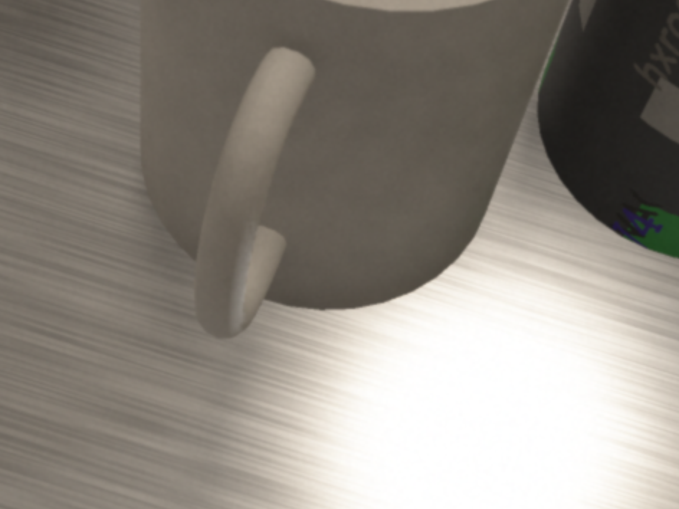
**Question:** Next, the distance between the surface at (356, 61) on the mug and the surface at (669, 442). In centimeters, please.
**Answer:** Roughly 13.4 centimeters.

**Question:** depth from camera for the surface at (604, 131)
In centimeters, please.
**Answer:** Roughly 35.1 centimeters.

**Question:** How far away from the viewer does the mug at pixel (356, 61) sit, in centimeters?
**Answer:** Roughly 27.4 centimeters.

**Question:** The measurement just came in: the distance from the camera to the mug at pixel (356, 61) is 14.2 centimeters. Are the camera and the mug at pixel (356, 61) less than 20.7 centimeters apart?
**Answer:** Yep.

